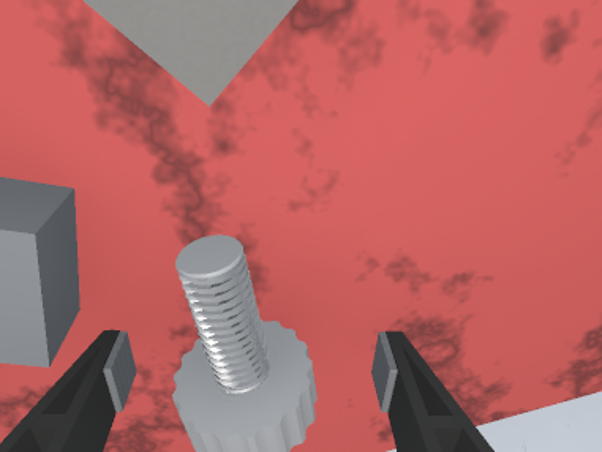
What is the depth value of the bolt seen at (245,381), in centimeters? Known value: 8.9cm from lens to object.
8.9cm

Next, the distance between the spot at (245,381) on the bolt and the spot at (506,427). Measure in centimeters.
43.6cm

